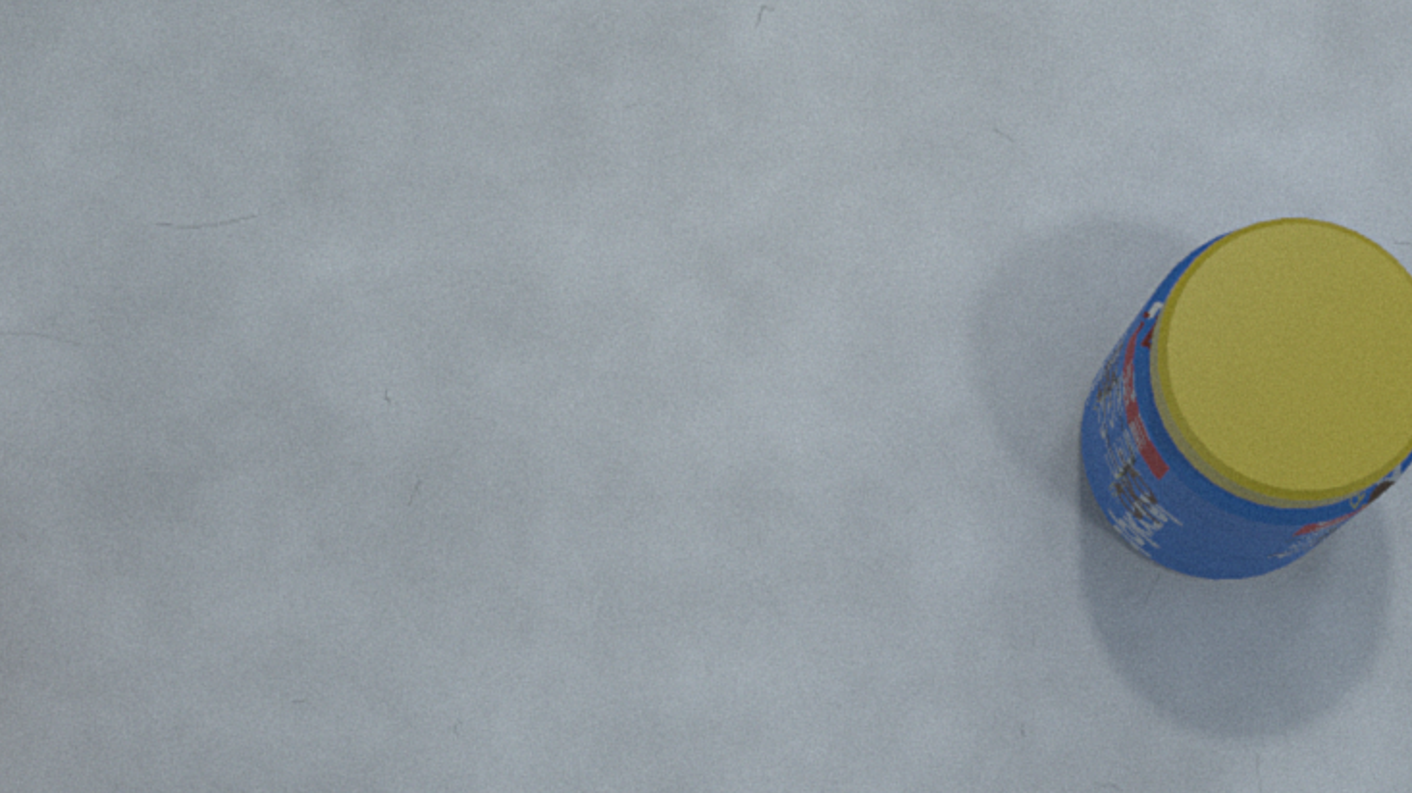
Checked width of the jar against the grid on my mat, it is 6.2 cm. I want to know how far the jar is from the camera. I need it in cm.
Around 81.1 cm

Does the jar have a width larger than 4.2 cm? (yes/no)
Yes

